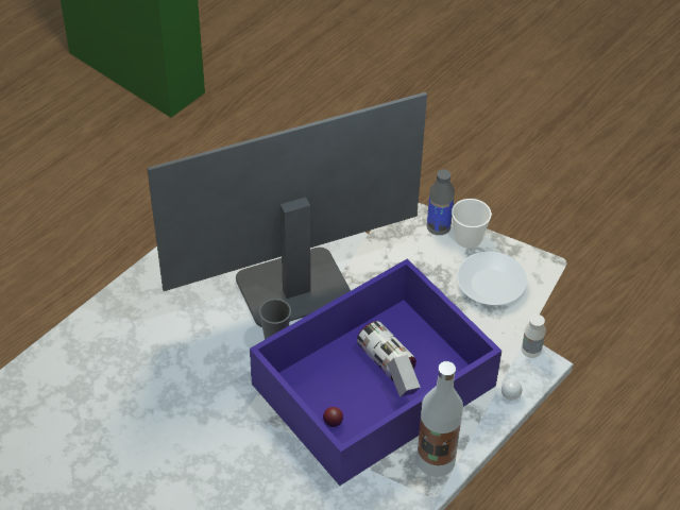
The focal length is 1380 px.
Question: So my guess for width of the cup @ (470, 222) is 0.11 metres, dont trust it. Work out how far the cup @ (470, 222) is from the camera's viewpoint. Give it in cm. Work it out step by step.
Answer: Actual span: about 7.6 cm
Opposite edges: (453, 223), (488, 223)
Span in the image = 488 - 453 = 35 px
Depth = focal length * actual span / span in the image = 1380 * 7.6 / 35 = 299.7 cm
